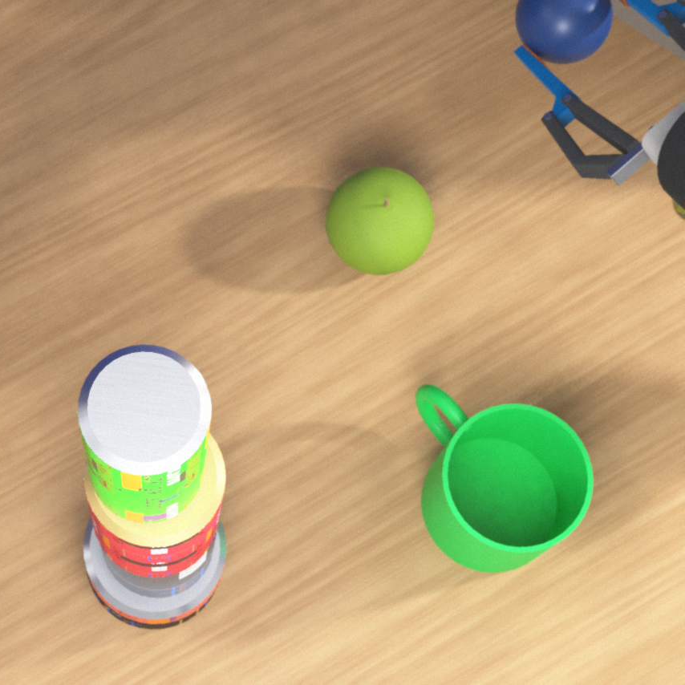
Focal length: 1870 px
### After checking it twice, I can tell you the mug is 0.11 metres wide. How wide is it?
0.11 metres

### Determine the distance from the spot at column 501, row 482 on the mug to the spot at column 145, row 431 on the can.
0.538 metres

